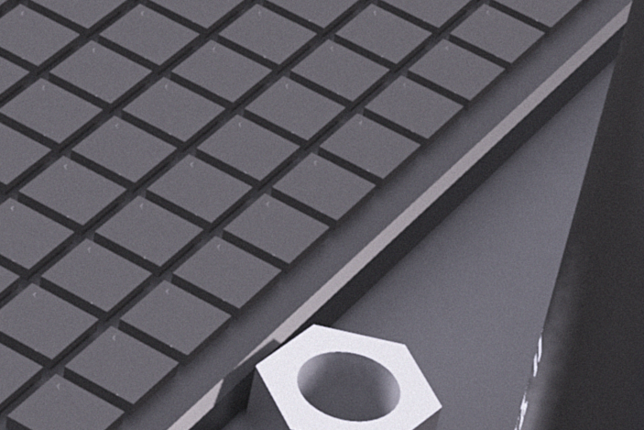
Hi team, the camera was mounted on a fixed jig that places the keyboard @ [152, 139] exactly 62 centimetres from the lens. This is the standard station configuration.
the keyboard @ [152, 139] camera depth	62 centimetres.
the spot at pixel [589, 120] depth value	67.4 centimetres.
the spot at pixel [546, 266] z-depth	63.5 centimetres.
